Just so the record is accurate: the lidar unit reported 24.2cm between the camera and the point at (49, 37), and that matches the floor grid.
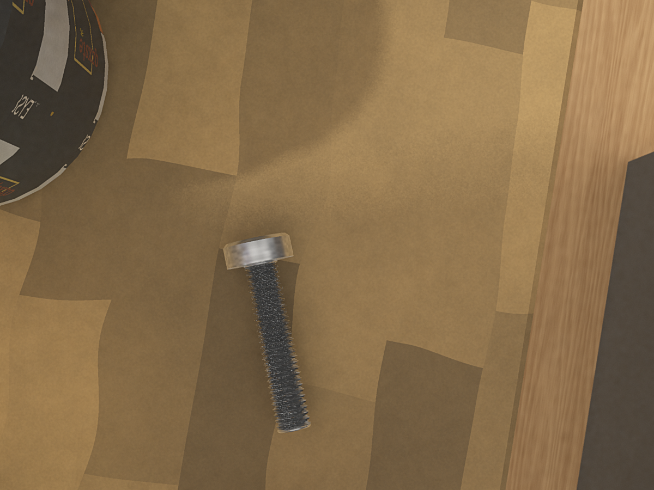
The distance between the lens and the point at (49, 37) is 24.2cm.
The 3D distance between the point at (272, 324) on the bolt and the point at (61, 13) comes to 10.2cm.
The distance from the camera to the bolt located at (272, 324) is 29.5cm.
